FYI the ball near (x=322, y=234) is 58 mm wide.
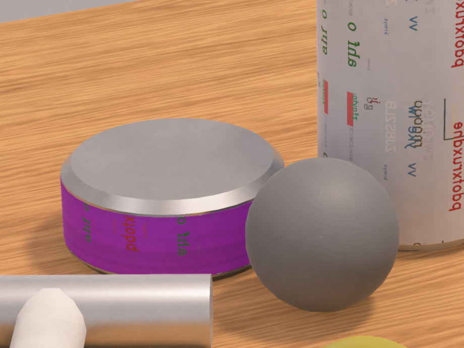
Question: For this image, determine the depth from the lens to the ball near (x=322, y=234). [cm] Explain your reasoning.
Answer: Physical size ~ 5.8 cm, as given
Edges: (267, 288), (376, 180)
Apparent size = sqrt((376 - 267)**2 + (288 - 180)**2) = 153 px
Focal length ~ 2340 px
Distance from the camera = focal length * physical size / apparent size = 2340 * 5.8 / 153 = 88.7 cm
